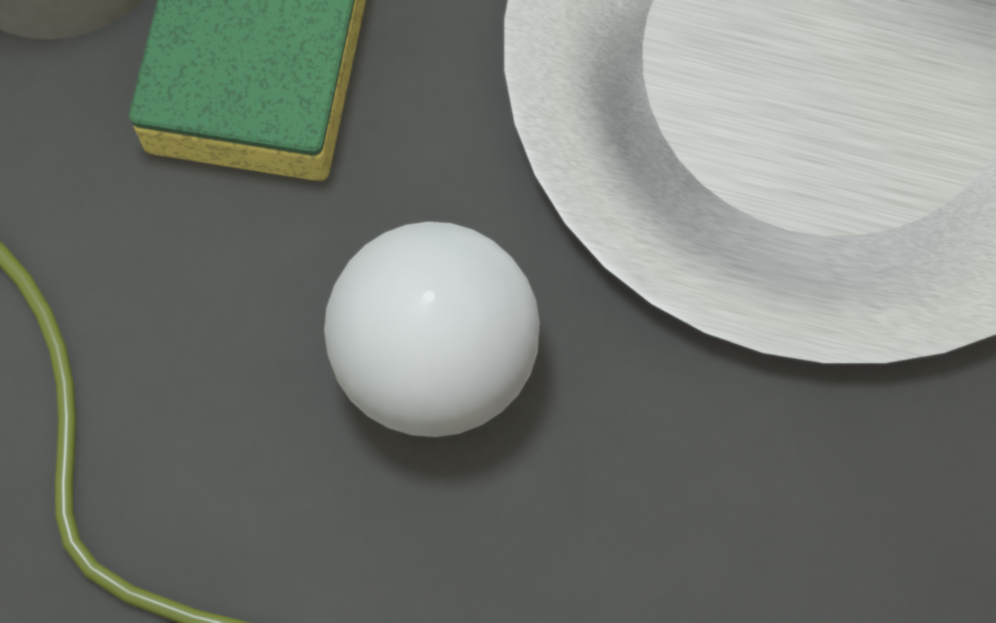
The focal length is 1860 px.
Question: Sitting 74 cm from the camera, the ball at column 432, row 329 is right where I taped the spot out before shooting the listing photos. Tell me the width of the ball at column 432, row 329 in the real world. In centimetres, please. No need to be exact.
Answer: 9

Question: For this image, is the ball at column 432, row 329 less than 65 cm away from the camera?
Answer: No

